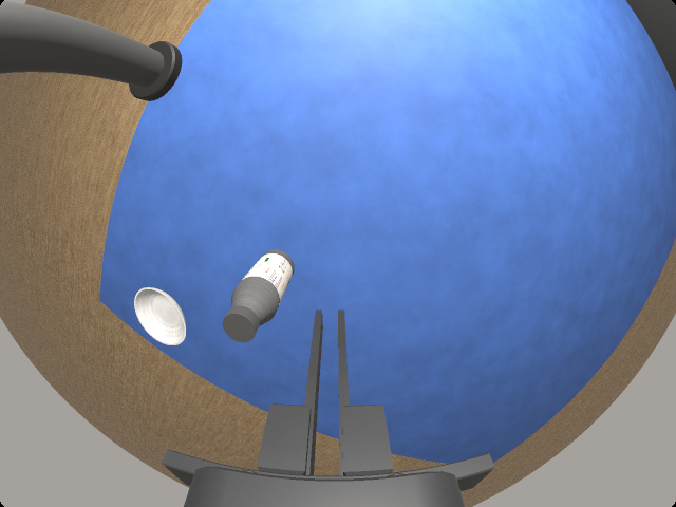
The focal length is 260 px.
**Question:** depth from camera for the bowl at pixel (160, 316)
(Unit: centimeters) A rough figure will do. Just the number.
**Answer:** 37

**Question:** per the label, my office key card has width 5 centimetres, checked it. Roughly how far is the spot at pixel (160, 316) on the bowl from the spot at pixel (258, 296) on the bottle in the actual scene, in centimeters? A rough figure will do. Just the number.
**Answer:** 28

